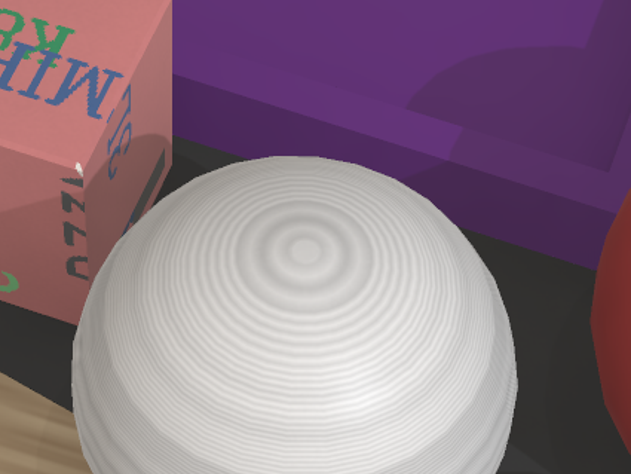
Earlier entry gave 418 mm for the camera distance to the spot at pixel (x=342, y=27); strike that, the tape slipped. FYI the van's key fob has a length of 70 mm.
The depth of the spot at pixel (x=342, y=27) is 417 mm.
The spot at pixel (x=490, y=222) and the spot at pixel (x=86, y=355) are 96 mm apart.
